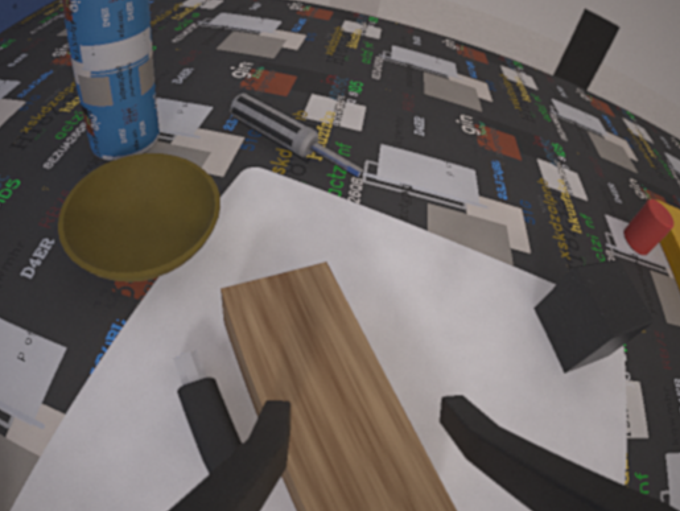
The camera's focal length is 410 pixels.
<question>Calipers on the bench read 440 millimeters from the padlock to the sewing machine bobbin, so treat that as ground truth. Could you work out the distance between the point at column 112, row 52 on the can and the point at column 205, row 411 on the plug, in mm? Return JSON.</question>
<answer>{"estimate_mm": 196}</answer>
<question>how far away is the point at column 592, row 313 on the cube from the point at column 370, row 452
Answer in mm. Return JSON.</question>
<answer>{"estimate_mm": 140}</answer>
